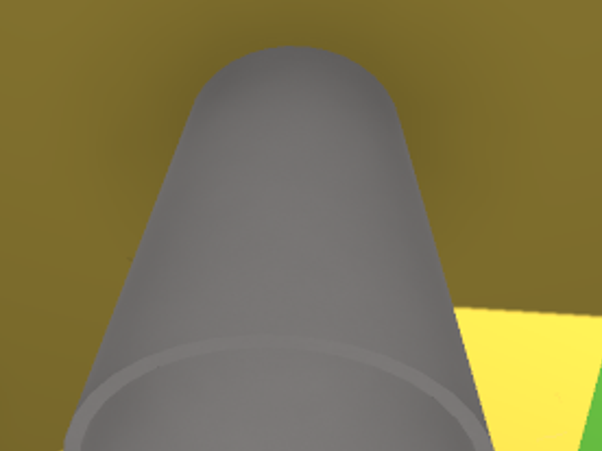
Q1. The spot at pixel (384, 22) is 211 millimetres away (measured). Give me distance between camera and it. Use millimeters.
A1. 211

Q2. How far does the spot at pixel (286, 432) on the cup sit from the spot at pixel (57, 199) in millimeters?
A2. 82

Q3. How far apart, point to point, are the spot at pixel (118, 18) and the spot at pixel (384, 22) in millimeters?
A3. 54

